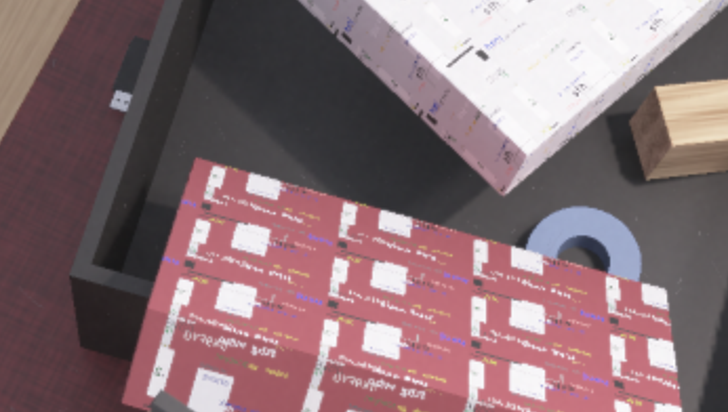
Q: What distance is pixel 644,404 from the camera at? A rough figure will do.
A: About 1.3 metres.
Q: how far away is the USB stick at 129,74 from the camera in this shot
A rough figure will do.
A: About 1.5 metres.
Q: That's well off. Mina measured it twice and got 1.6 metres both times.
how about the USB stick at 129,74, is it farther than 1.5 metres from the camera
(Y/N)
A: Y.
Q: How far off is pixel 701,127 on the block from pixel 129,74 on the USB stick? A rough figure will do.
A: About 0.4 metres.
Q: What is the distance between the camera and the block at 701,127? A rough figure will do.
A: About 1.5 metres.
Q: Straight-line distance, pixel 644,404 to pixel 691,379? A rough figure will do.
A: About 0.2 metres.
